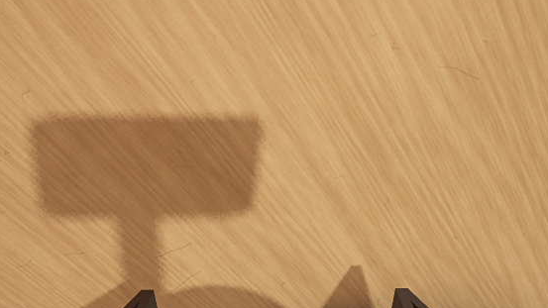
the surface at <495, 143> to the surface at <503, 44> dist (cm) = 3.8
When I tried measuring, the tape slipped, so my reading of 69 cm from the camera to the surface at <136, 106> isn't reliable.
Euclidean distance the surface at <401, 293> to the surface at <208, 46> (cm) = 10.4
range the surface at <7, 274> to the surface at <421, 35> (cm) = 19.1
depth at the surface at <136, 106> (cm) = 14.1
